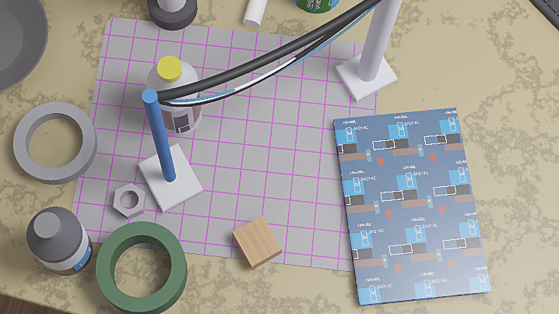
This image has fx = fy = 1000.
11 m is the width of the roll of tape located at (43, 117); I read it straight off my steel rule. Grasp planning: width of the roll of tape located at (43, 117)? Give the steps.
11 m can't be right, so I'll go by the picture.
Distance from the camera: about 131.6 cm
Opposite edges: (18, 162), (91, 125)
Size in the image = sqrt((91 - 18)^2 + (162 - 125)^2) = 82 px
Physical size = distance from the camera * size in the image / focal length = 131.6 * 82 / 1000 = 10.8 cm
